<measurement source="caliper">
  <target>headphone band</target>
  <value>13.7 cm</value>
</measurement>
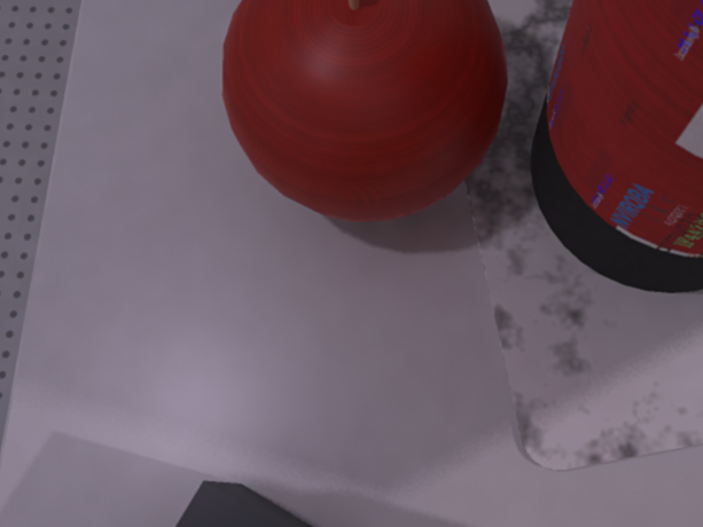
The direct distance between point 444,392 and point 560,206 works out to 6.8 cm.
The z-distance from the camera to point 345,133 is 20.9 cm.
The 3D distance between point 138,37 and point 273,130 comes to 11.3 cm.
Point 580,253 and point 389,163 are 8 cm apart.
